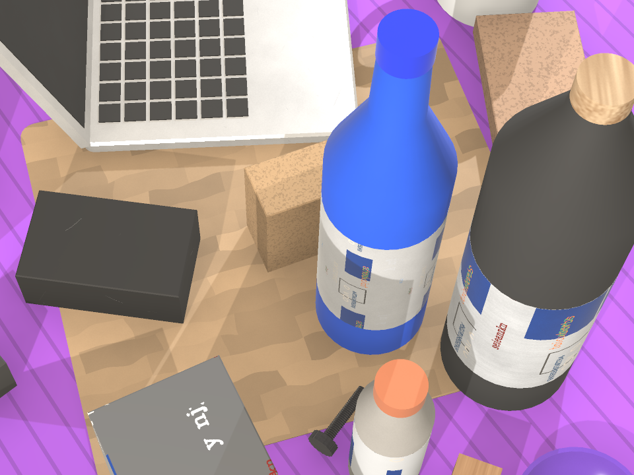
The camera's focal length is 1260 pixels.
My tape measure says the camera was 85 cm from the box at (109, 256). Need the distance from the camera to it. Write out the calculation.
Depth ≈ 85.0 cm (as stated)
No estimate is needed, so the answer is 85.0 cm.
